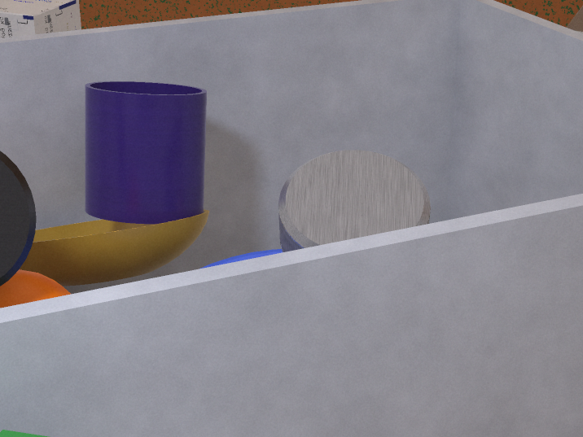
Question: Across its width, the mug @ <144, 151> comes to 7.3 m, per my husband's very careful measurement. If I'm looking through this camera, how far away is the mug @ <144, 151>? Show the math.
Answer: 7.3 m can't be right, so I'll go by the picture.
True size ≈ 7.3 cm
Edge pixels: (85, 152), (204, 152)
Size in pixels = 204 - 85 = 119 px
Focal length ≈ 1220 px
Distance = focal length * true size / size in pixels = 1220 * 7.3 / 119 = 74.8 cm
